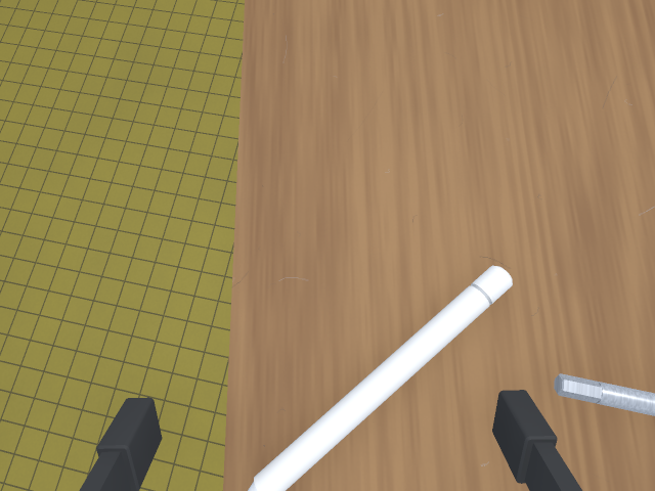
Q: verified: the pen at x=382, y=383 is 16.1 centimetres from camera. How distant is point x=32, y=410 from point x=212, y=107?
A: approx. 16 centimetres
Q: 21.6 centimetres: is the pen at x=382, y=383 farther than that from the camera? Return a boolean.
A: false
